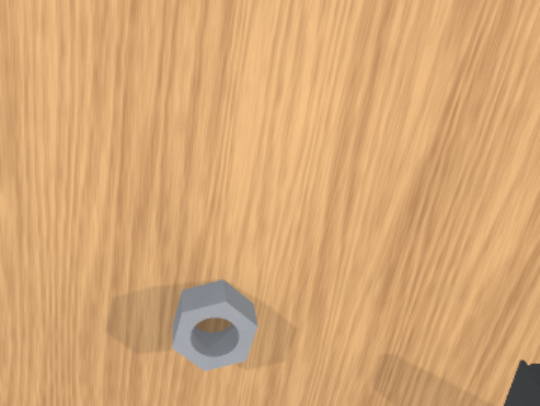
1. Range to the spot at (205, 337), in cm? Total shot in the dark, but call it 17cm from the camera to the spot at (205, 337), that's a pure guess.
~21.4cm
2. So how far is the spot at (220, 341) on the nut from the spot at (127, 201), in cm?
~6cm
